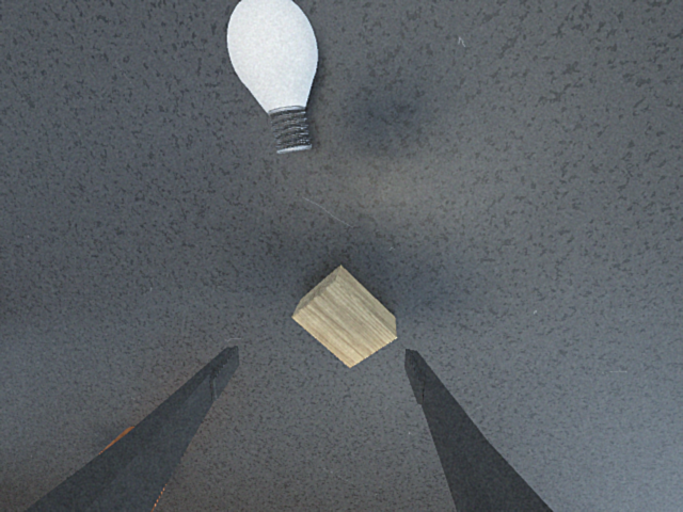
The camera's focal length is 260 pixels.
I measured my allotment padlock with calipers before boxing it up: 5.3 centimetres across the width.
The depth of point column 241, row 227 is 16 centimetres.
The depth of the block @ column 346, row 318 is 14.9 centimetres.
